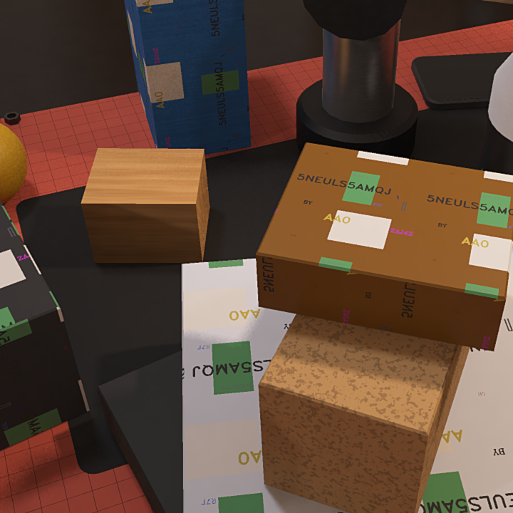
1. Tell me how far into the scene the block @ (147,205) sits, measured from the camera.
About 18.8 in.
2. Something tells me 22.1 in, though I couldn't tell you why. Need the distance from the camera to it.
About 18.8 in.
